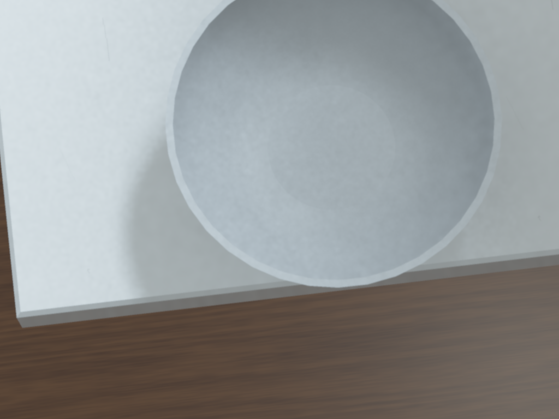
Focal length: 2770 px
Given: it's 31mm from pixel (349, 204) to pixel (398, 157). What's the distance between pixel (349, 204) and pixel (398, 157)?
31mm.
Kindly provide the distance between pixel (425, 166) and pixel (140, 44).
141mm.
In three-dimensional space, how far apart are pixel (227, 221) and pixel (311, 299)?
719mm.
